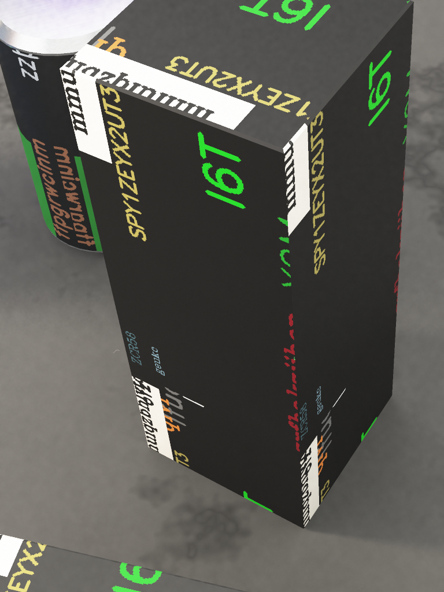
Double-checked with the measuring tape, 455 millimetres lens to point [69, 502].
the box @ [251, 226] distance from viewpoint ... 322 millimetres
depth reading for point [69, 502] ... 455 millimetres
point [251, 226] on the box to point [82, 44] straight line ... 160 millimetres
